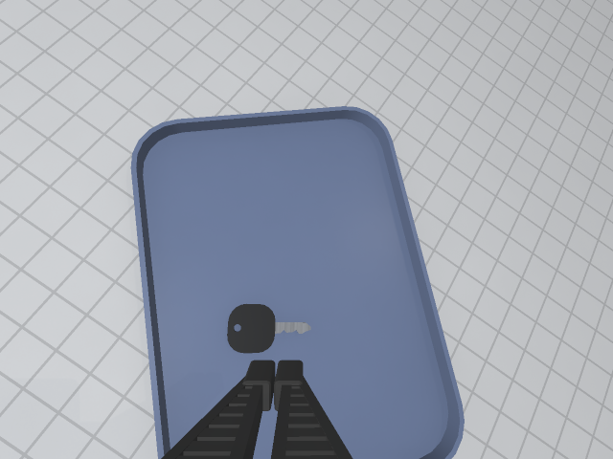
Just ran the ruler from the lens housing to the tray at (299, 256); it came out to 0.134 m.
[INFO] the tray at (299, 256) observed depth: 0.134 m.
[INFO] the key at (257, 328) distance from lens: 0.123 m.
